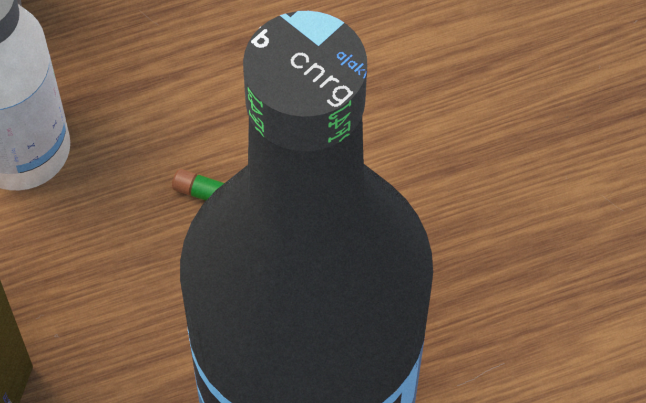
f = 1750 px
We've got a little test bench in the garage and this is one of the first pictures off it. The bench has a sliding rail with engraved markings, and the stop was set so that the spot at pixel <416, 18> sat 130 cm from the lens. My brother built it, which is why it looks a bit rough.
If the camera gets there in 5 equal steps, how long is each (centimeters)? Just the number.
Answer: 26
